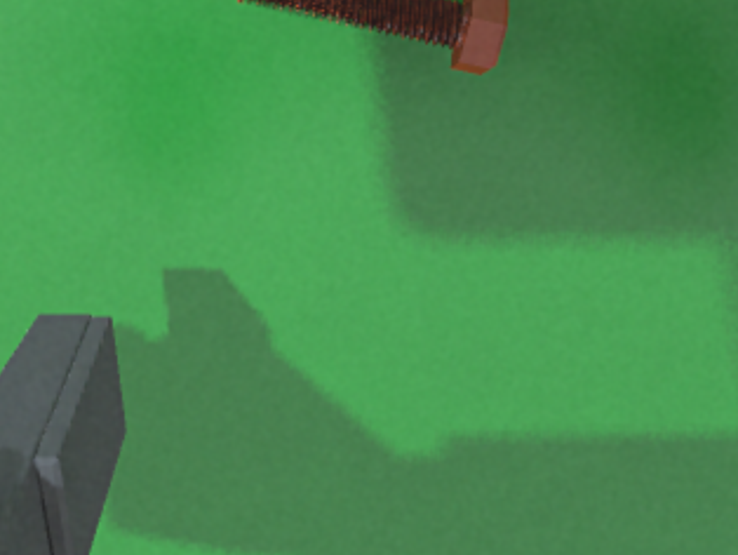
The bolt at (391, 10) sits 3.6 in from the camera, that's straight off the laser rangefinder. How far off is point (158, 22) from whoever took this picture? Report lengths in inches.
3.8 in.
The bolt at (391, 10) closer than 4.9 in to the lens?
Yes.
